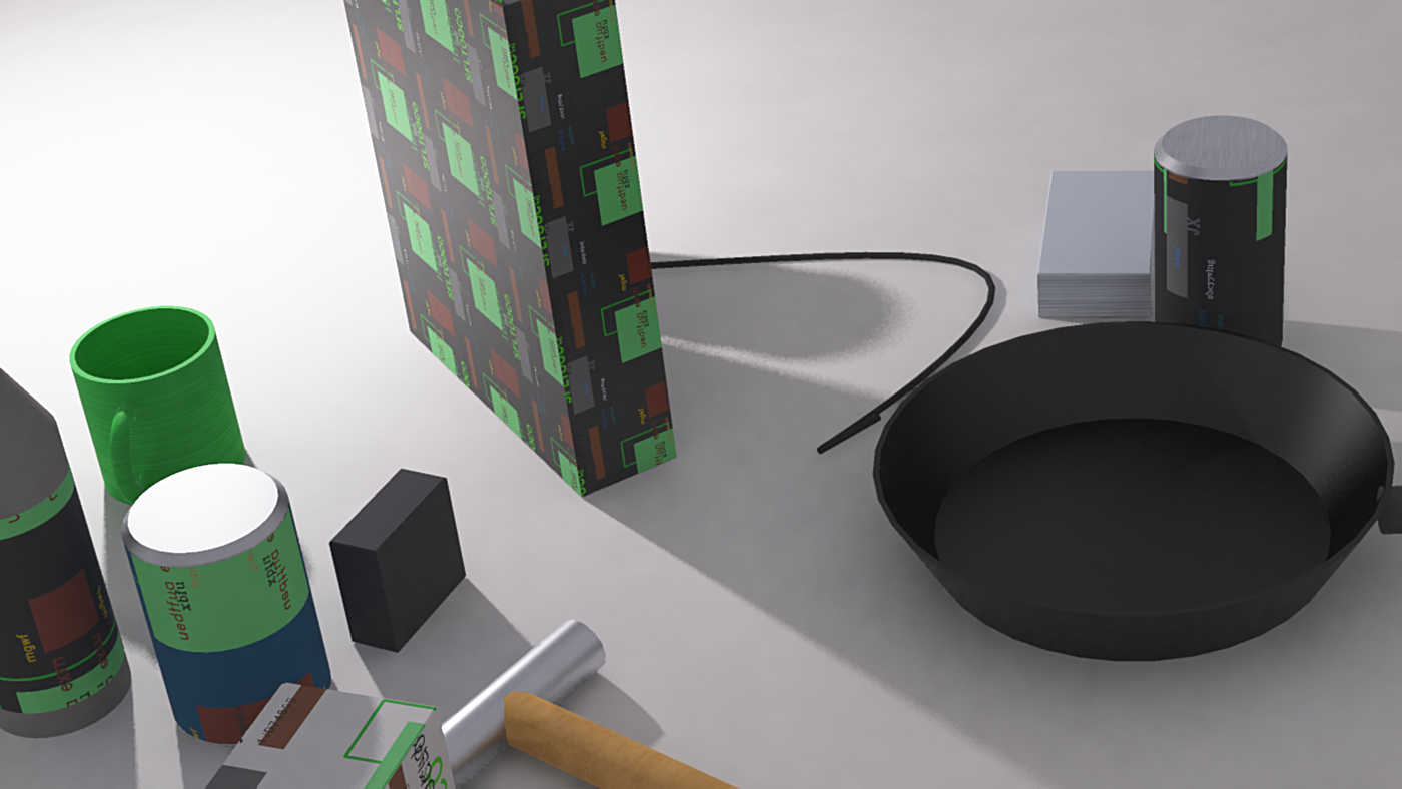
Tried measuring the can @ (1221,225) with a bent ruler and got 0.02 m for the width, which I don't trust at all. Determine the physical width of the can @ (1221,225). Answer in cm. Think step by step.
Distance ≈ 124.8 cm
Edge pixels: (1154, 228), (1285, 231)
Size in pixels = √((1285 - 1154)² + (231 - 228)²) = 131 px
Focal length ≈ 2470 px
True size = distance · size in pixels / focal length = 124.8 · 131 / 2470 = 6.6 cm
